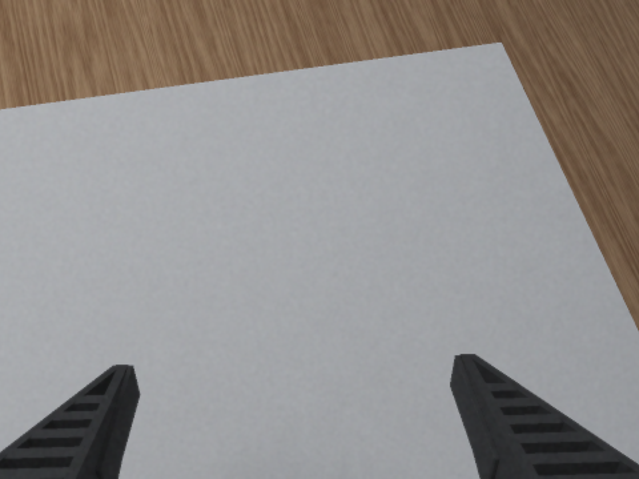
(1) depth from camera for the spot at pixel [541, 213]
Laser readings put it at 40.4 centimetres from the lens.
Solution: 40.4 centimetres
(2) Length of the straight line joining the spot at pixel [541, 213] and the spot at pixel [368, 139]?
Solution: 13.4 centimetres
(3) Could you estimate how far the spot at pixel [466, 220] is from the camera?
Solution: 38.6 centimetres
